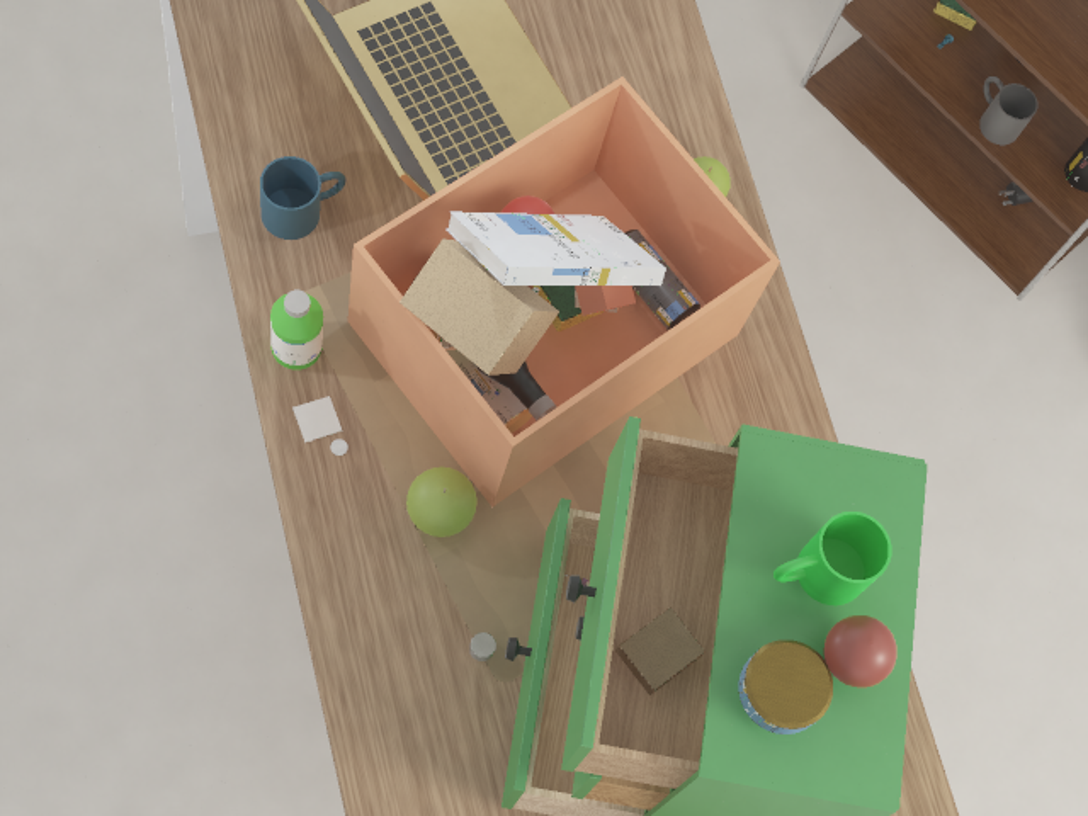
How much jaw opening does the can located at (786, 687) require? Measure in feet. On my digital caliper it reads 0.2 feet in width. 0.2 feet
